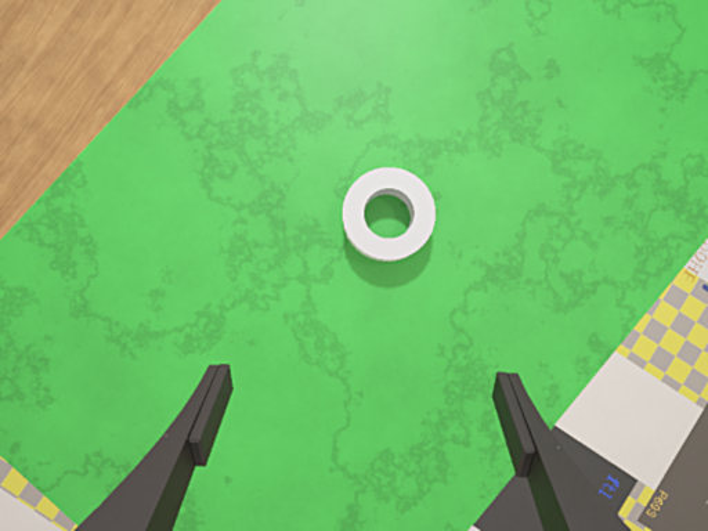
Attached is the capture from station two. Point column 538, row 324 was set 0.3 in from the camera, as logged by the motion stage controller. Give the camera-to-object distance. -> It looks closer to 12.1 in, so I'd double-check that 0.3 in.
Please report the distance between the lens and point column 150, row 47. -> 43.1 in
